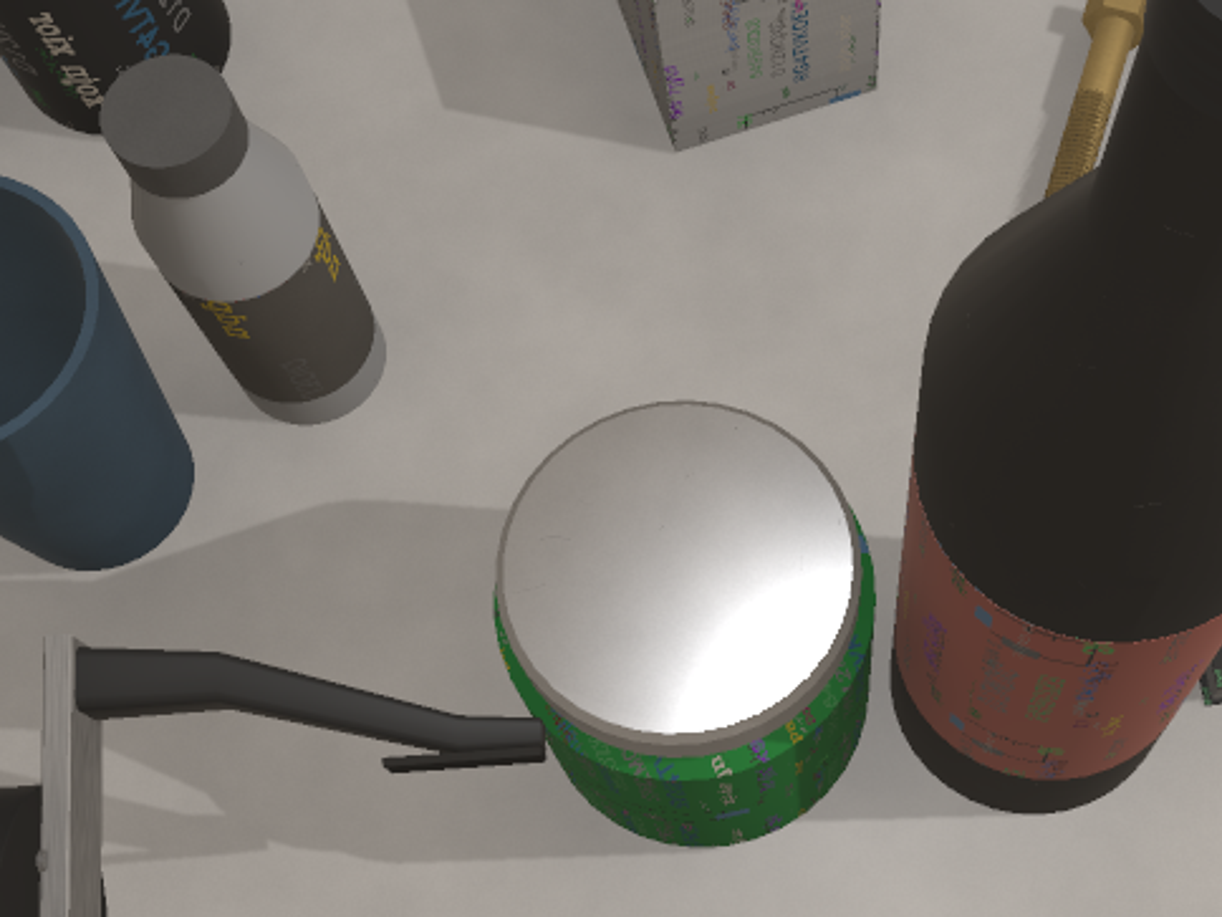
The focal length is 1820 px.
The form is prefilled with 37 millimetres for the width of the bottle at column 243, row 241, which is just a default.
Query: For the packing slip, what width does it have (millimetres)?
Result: 41
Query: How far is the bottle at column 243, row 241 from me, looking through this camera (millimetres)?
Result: 437
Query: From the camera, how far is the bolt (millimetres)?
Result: 540
